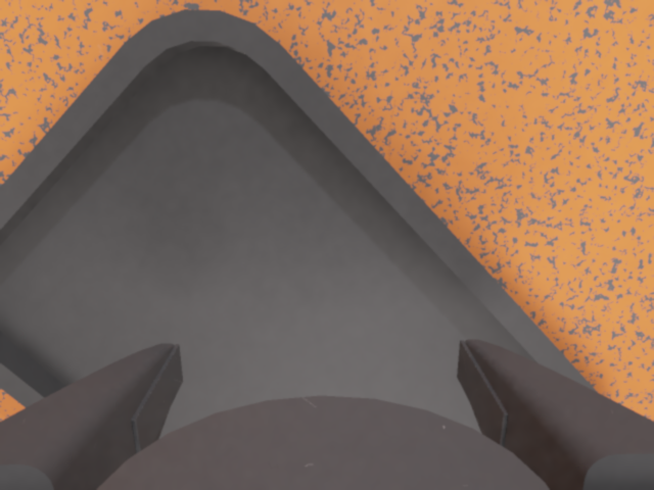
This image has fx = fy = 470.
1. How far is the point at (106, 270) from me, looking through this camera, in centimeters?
14.8 centimetres
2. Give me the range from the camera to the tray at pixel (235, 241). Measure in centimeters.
14.5 centimetres
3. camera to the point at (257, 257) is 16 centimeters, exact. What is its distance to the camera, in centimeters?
16 centimetres
